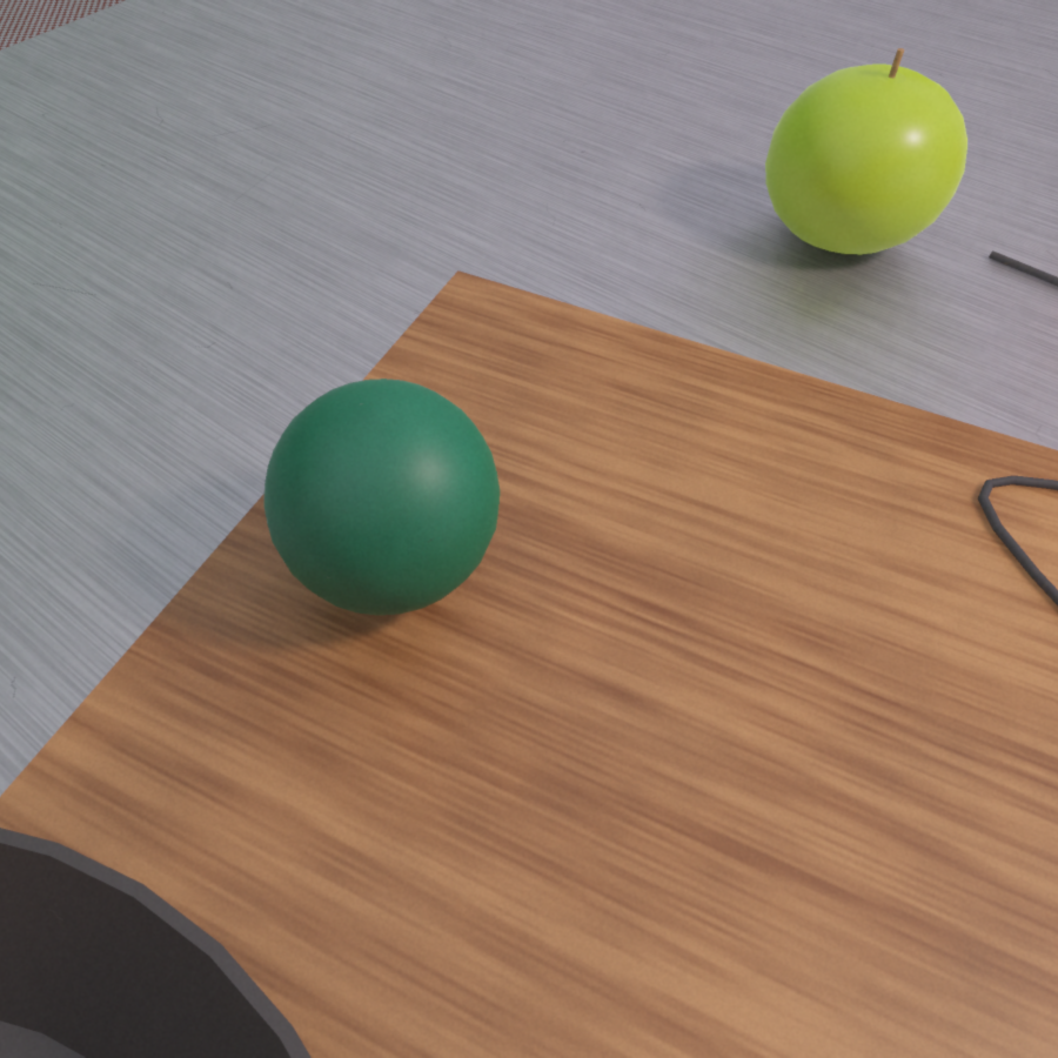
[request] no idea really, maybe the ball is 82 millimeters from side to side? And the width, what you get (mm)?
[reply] 63
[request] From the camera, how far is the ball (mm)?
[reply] 256
